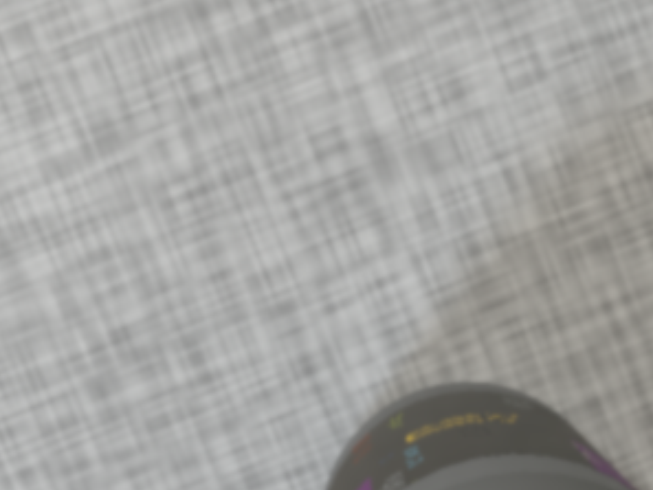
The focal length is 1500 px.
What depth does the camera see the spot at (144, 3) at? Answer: 32.8 cm
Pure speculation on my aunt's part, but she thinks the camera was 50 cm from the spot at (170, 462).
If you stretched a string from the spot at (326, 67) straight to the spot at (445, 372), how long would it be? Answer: 7.2 cm
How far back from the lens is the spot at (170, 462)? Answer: 33.2 cm
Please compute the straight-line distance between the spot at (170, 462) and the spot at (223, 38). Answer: 9.4 cm
